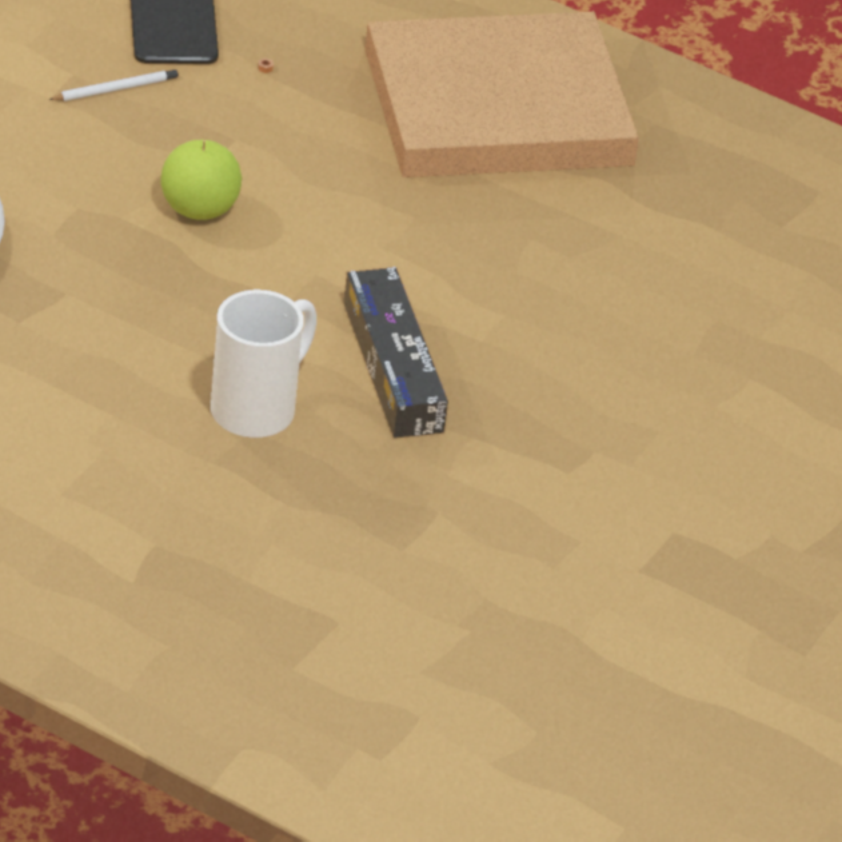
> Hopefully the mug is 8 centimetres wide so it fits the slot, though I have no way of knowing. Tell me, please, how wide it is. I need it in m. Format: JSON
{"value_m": 0.07}
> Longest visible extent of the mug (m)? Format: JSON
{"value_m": 0.12}
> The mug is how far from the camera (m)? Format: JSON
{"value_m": 3.98}
